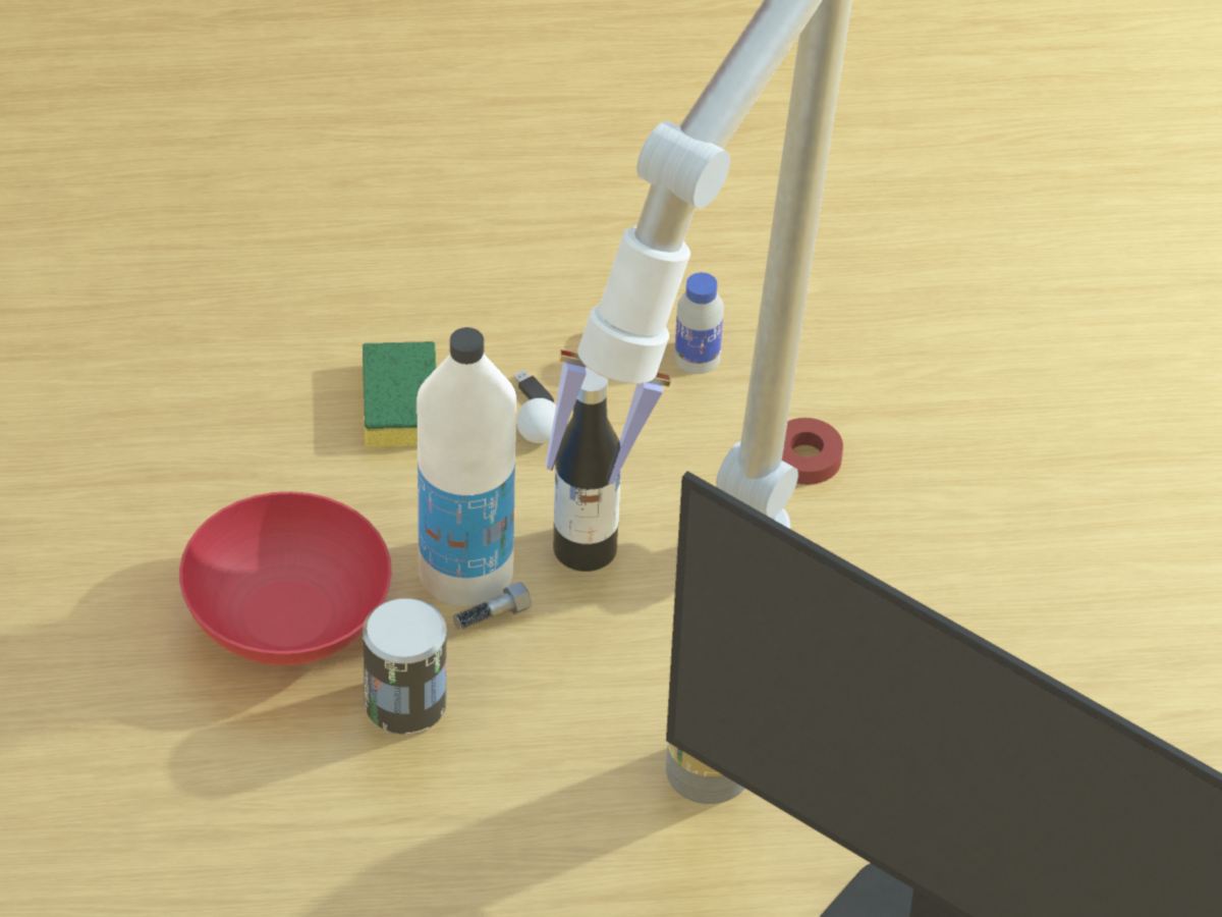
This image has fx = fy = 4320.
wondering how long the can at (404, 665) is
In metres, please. 0.13
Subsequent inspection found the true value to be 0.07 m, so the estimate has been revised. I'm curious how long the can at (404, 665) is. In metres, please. 0.07
